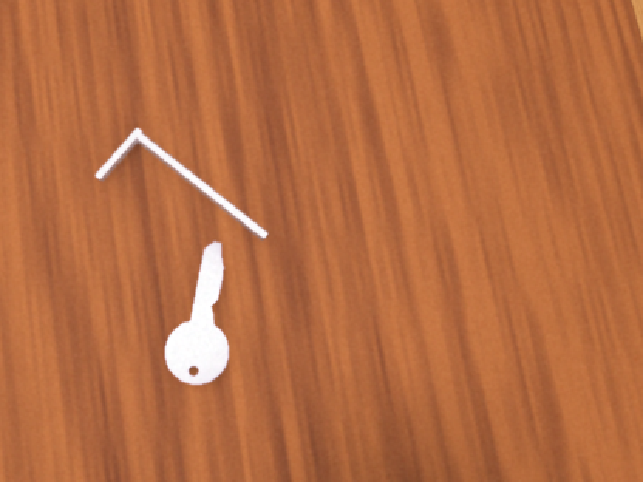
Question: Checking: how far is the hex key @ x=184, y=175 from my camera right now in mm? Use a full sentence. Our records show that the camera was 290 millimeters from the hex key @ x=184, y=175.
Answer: The camera is separated from the hex key @ x=184, y=175 by 290 millimeters.

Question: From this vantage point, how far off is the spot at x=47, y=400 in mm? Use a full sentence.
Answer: In camera coordinates, the spot at x=47, y=400 has a depth of 271 millimeters.

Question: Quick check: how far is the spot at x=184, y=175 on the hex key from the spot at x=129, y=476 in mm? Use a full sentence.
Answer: As the crow flies, the spot at x=184, y=175 on the hex key to the spot at x=129, y=476 is 118 millimeters.

